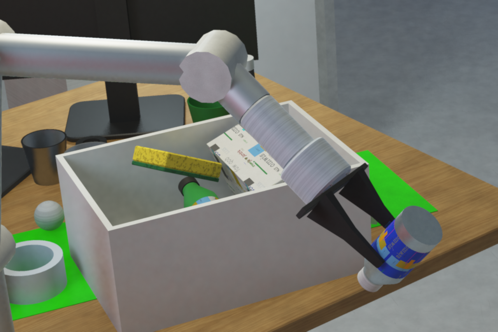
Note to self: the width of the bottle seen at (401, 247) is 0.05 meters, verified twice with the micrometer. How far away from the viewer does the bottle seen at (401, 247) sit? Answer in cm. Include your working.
Physical size ≈ 5.0 cm, as given
Edges: (380, 234), (414, 267)
Size in pixels = √((414 - 380)² + (267 - 234)²) = 47 px
Focal length ≈ 1300 px
Depth = focal length × physical size / size in pixels = 1300 × 5.0 / 47 = 138.3 cm
